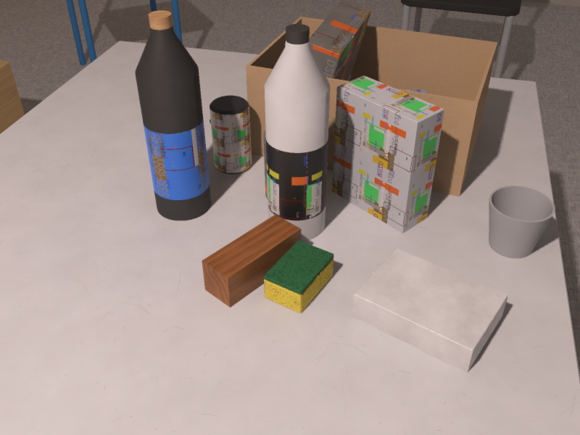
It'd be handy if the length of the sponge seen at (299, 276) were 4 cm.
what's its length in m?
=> 0.096 meters.
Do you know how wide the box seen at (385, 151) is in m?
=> 0.163 meters.
